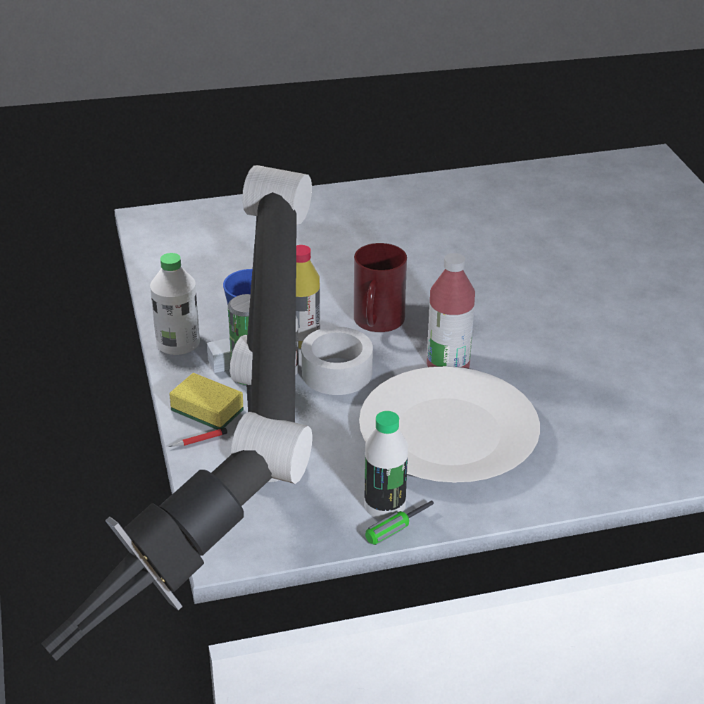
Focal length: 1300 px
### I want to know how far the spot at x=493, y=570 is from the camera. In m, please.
2.8 m

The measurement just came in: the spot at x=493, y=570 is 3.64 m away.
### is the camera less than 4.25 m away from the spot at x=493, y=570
yep

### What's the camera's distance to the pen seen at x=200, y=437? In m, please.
2.36 m

